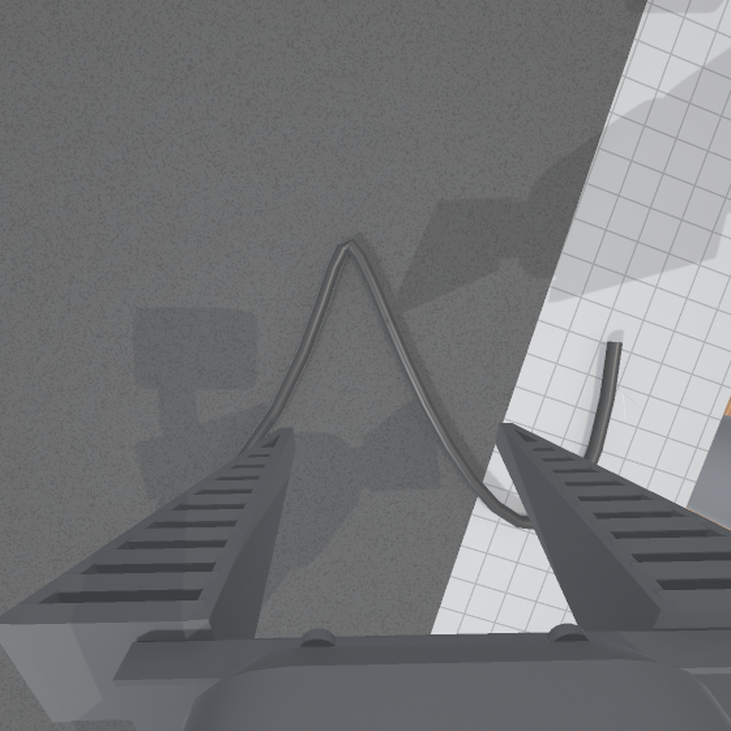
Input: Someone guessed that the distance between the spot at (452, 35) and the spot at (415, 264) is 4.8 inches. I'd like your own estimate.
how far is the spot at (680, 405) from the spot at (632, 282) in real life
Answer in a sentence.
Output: Taking depth into account, the spot at (632, 282) and the spot at (680, 405) are 2.9 inches apart.
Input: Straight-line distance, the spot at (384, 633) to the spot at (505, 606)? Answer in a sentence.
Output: In the real scene, the spot at (384, 633) and the spot at (505, 606) are separated by 2.7 inches, point to point.
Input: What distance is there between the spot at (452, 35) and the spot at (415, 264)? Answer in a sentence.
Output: The distance from the spot at (452, 35) to the spot at (415, 264) is 4.4 inches.
